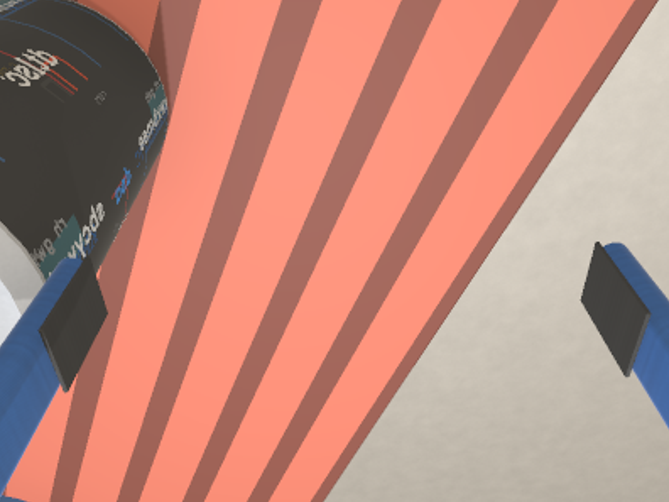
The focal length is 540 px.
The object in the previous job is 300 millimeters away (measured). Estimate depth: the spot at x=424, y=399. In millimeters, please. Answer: about 1773 millimeters
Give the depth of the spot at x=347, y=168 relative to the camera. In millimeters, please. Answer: about 214 millimeters
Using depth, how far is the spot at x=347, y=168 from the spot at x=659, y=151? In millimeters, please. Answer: about 1302 millimeters
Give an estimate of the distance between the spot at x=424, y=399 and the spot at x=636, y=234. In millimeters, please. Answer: about 800 millimeters
